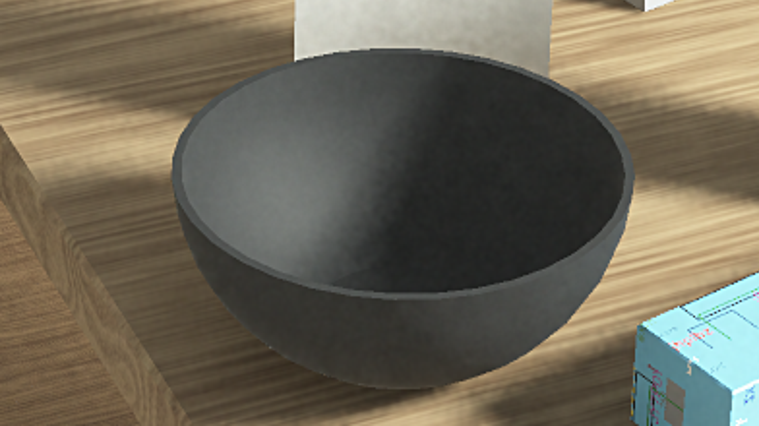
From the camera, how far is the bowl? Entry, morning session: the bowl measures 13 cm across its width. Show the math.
True span = 13.0 cm (given)
Edge pixels: (179, 218), (626, 218)
Apparent span = 626 − 179 = 447 px
Focal length ≈ 3480 px
Distance = focal length × true span / apparent span = 3480 × 13.0 / 447 = 101.2 cm
